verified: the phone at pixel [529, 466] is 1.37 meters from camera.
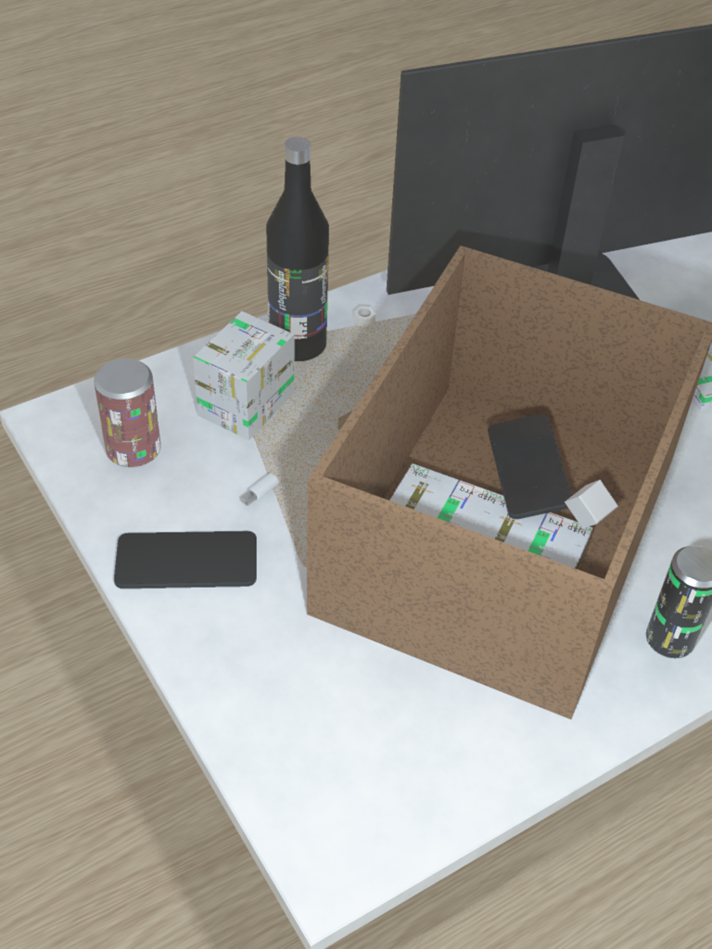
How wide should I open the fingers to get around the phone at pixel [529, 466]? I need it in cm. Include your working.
Distance ≈ 137.0 cm (from the question)
Endpoints: (498, 474), (560, 459)
Apparent size = √((560 - 498)² + (474 - 459)²) = 64 px
Focal length ≈ 1240 px
True size = distance · apparent size / focal length = 137.0 · 64 / 1240 = 7.1 cm
